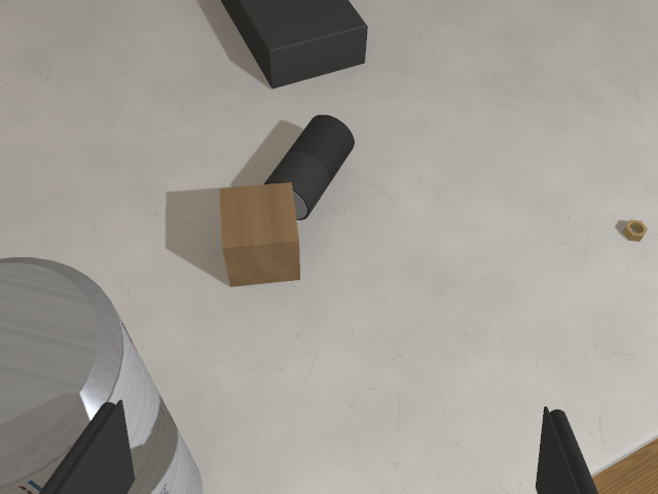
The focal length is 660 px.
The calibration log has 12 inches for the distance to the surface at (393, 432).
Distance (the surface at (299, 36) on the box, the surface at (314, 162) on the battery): 4 inches
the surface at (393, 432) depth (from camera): 12 inches
